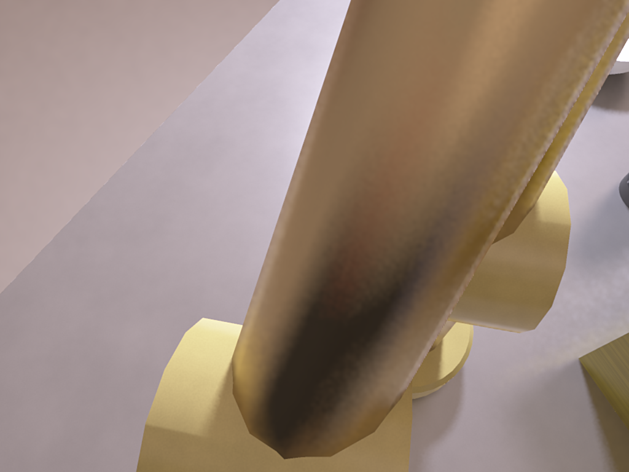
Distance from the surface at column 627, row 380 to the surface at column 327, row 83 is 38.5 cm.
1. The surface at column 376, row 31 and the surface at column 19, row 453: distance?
45.3 cm.
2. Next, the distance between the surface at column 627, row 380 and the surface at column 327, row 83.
38.5 cm.
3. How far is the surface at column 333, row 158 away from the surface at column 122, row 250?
41.2 cm.
